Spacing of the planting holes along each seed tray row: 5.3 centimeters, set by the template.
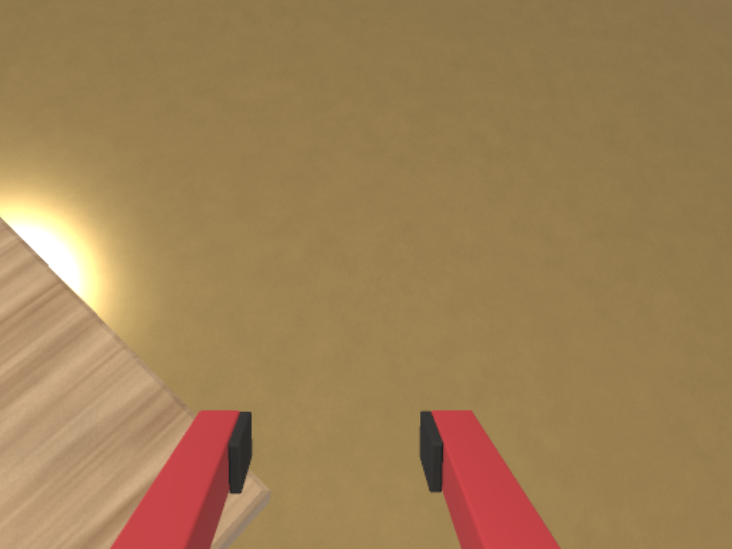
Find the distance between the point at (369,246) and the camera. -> roughly 129.9 centimeters
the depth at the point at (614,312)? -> roughly 131.8 centimeters
